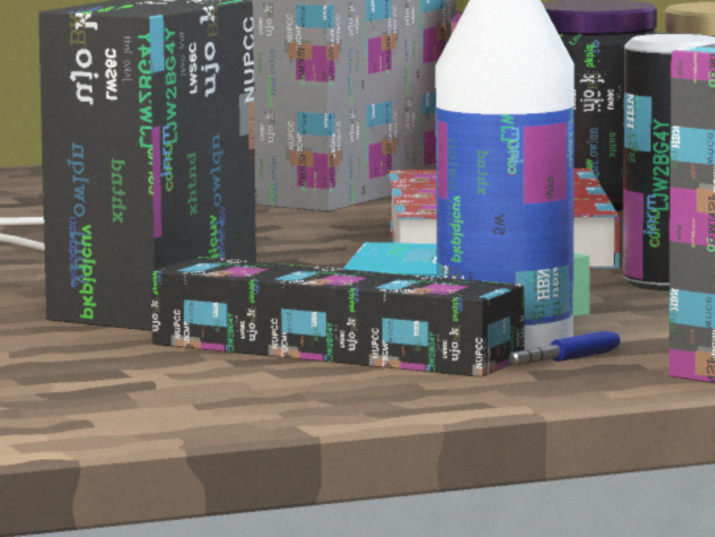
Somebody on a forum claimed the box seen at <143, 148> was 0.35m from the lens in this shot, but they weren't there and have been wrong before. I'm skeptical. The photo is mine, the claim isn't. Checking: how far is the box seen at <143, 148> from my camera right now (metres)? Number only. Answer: 1.7
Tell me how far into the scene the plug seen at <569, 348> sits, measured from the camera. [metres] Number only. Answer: 1.63
